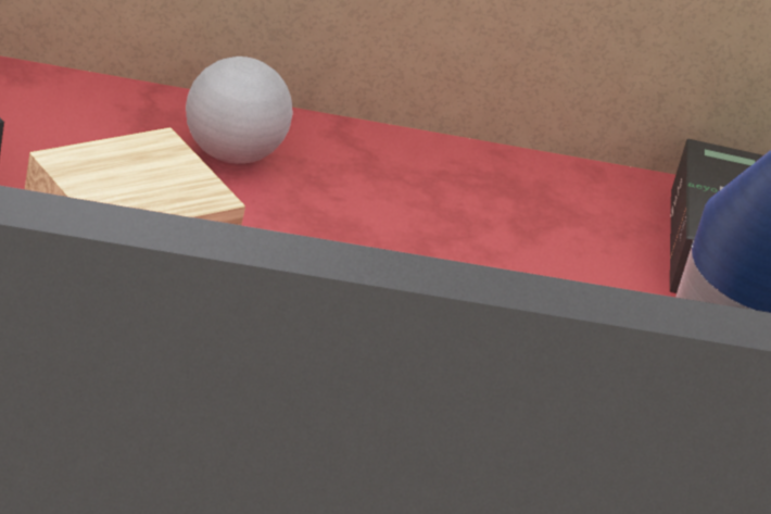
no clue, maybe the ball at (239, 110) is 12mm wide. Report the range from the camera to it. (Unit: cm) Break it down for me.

Real span ~ 4.2 cm
Opposite edges: (186, 110), (291, 110)
Apparent span = 291 - 186 = 105 px
Focal length ~ 2620 px
Depth = focal length * real span / apparent span = 2620 * 4.2 / 105 = 104.8 cm
